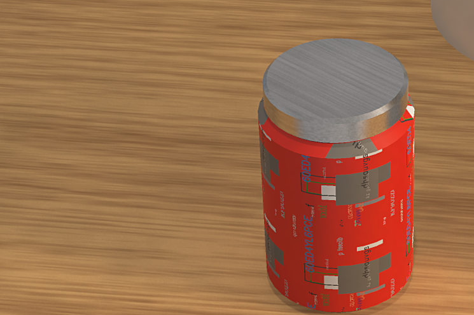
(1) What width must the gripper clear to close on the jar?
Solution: 7.5 cm
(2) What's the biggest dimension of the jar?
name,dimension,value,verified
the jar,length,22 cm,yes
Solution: 22 cm
